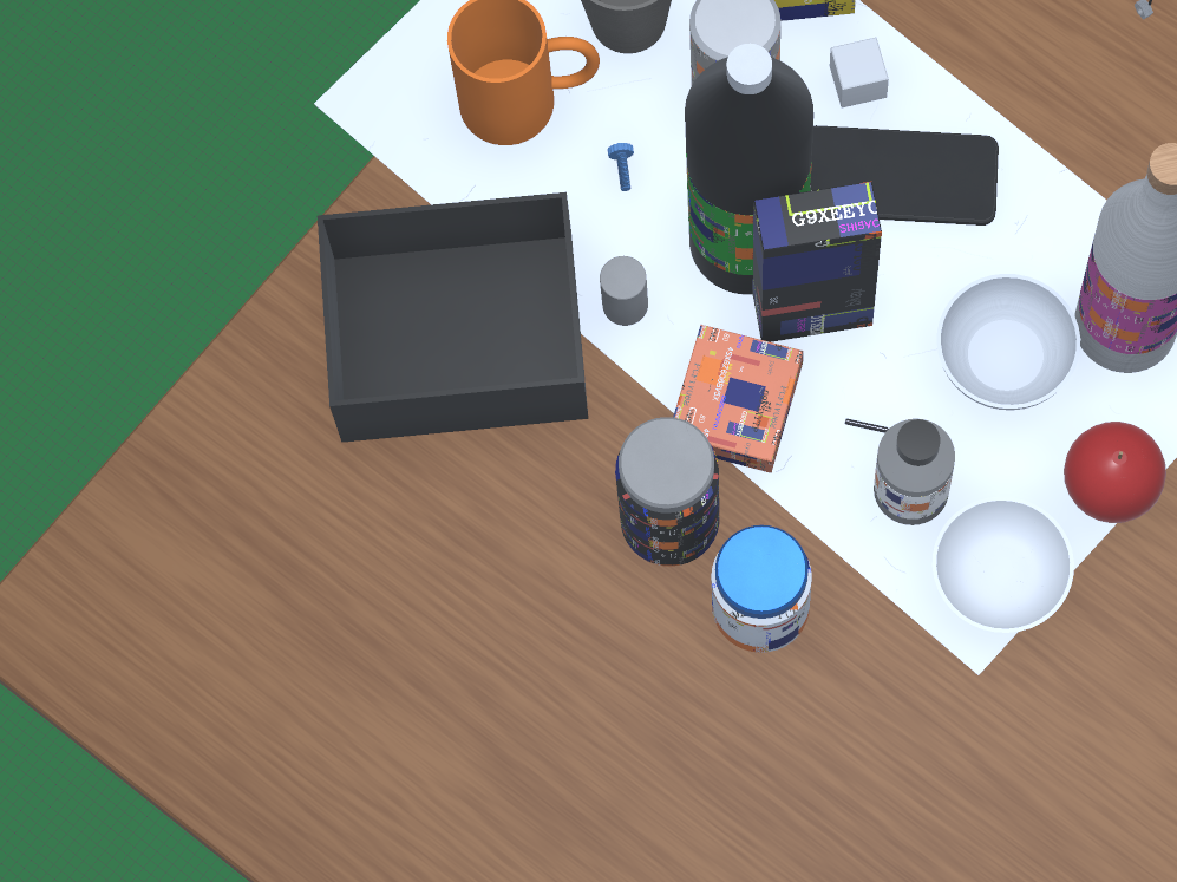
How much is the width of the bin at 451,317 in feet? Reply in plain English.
That'd be about 0.6 feet.

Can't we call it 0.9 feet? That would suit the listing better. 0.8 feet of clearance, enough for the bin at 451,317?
Yes

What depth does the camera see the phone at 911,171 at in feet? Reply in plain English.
8.6 feet, roughly.

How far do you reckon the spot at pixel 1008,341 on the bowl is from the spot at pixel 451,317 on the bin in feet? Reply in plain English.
They're about 1.3 feet apart.

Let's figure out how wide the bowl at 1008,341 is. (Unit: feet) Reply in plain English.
About 0.3 feet.

